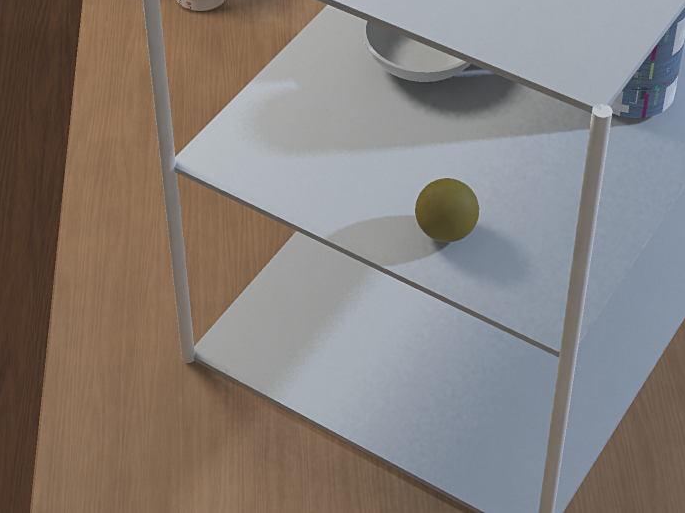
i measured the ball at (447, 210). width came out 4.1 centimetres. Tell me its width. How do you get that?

Real size ≈ 4.1 cm (given)
Answer: 4.1 cm
